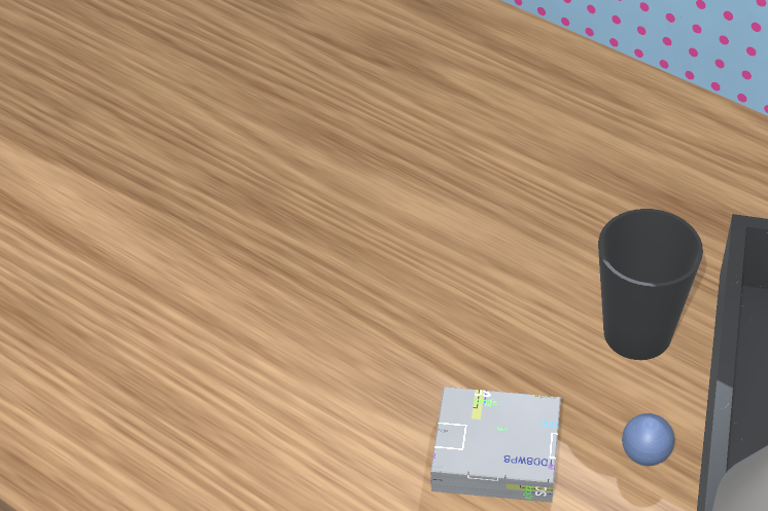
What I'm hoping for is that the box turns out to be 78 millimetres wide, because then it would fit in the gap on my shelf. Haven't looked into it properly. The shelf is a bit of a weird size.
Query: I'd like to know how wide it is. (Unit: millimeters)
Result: 91
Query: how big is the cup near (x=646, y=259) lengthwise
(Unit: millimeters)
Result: 122
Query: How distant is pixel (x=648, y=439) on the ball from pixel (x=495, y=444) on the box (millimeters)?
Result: 114
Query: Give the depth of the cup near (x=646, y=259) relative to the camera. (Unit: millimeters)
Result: 1116
